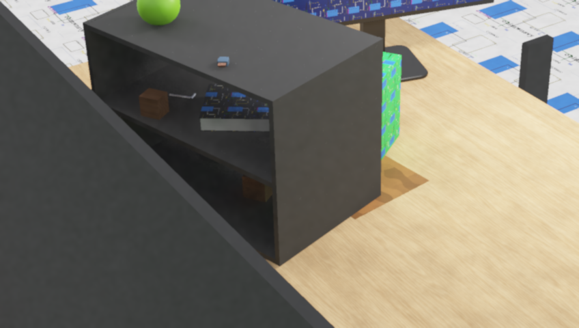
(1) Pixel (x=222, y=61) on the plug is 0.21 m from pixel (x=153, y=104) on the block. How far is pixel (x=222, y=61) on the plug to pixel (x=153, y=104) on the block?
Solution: 0.21 m
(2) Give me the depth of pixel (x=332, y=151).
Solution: 1.92 m
